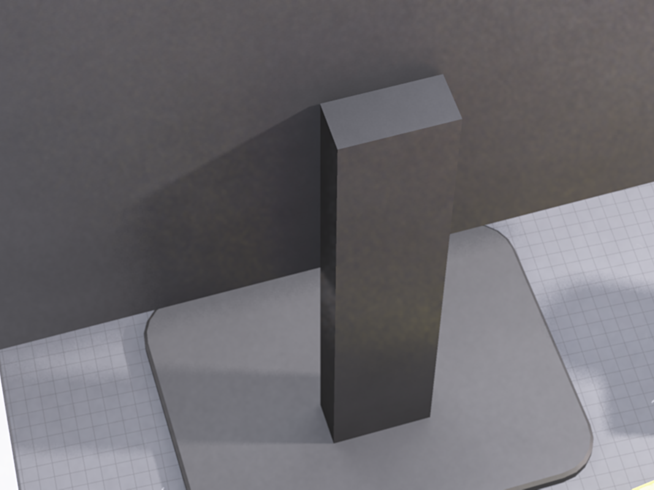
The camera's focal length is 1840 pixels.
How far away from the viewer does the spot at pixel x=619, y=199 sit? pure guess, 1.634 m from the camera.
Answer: approximately 1.091 m
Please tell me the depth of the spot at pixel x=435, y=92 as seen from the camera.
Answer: approximately 0.782 m
